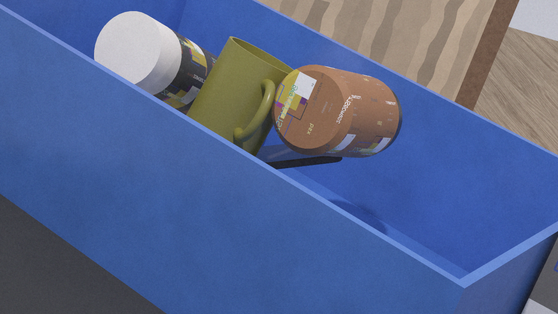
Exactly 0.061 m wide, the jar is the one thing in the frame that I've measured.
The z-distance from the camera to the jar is 0.715 m.
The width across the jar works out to 0.061 m.
